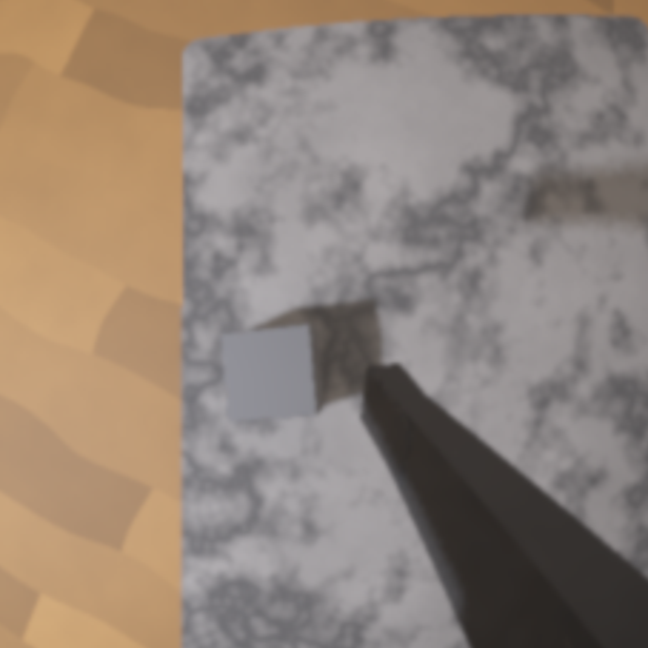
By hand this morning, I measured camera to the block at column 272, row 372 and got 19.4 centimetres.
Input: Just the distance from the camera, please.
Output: Based on your figure, 19.4 centimetres.
